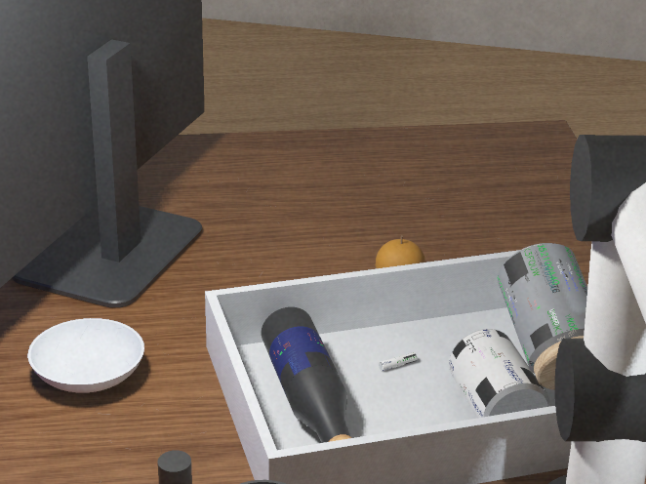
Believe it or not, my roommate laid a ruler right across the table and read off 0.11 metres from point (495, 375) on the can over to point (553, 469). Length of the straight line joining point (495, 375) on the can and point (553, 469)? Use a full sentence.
The 3D distance between point (495, 375) on the can and point (553, 469) comes to 0.11 metres.

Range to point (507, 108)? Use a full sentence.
In camera coordinates, point (507, 108) has a depth of 3.68 metres.

